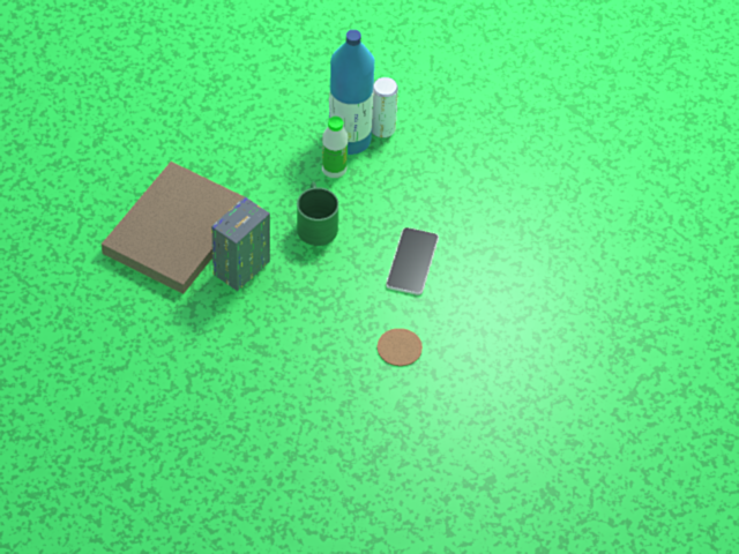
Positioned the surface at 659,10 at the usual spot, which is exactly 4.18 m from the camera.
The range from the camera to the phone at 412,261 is 3.81 m.
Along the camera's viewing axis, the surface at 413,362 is 3.7 m out.
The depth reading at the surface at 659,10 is 4.18 m.
